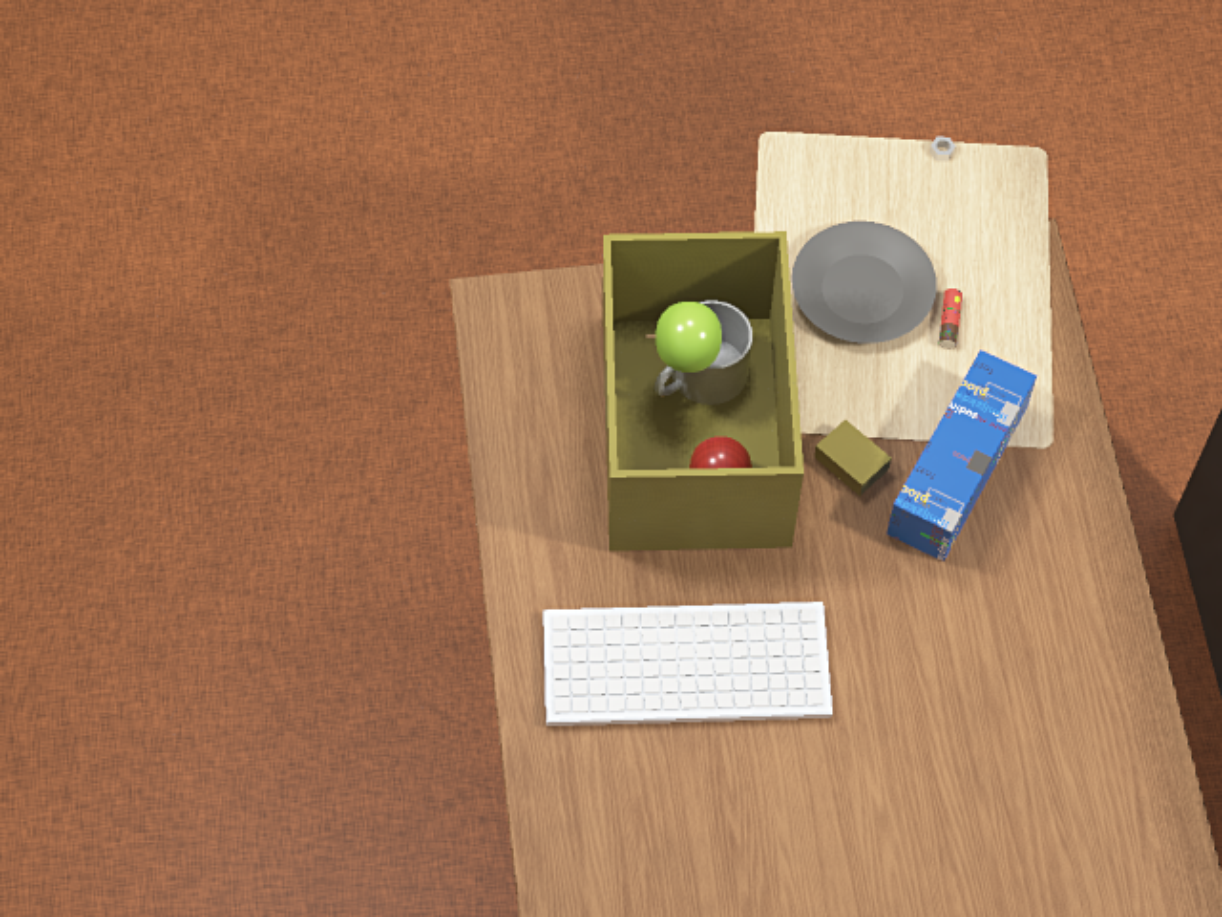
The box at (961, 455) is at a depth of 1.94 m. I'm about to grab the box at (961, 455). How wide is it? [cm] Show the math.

Distance = 194.0 cm (from the question)
Endpoints: (929, 437), (992, 471)
Size in the image = sqrt((992 - 929)**2 + (471 - 437)**2) = 72 px
Focal length ~ 2430 px
Actual size = distance * size in the image / focal length = 194.0 * 72 / 2430 = 5.7 cm
